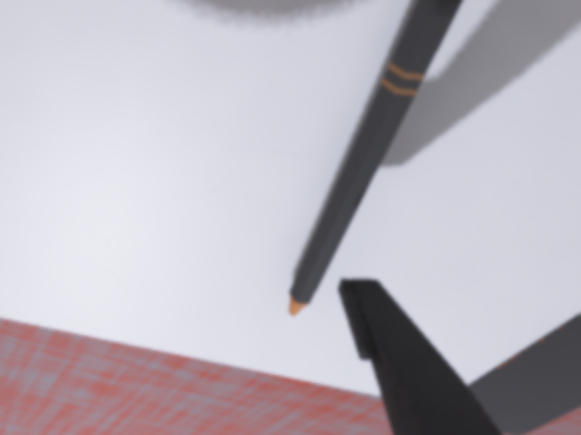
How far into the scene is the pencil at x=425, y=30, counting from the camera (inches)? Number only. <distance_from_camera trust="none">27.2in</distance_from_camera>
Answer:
4
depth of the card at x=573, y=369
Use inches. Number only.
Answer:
8.8
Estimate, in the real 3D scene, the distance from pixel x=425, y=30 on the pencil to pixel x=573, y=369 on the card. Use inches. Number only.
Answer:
6.7
